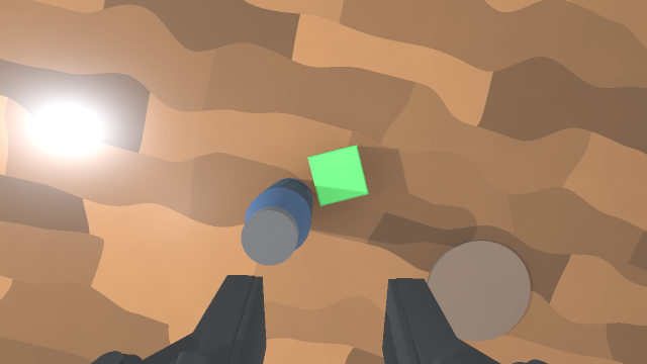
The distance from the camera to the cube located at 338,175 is 28.6 cm.
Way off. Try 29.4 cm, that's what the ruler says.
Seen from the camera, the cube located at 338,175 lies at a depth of 29.4 cm.
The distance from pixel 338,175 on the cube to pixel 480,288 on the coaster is 17.8 cm.
